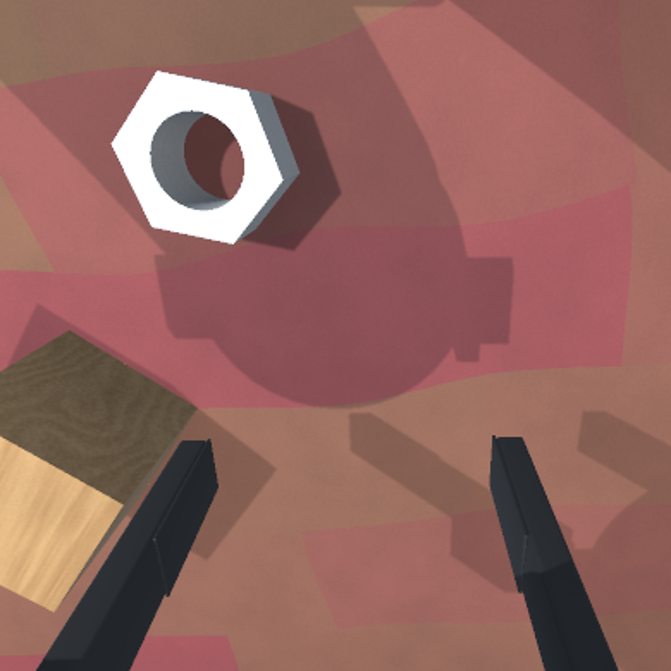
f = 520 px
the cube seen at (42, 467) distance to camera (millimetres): 144
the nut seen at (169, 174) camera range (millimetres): 147
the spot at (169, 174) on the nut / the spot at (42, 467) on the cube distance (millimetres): 83
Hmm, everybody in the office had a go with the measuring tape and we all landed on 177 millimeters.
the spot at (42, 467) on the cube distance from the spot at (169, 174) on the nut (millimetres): 177
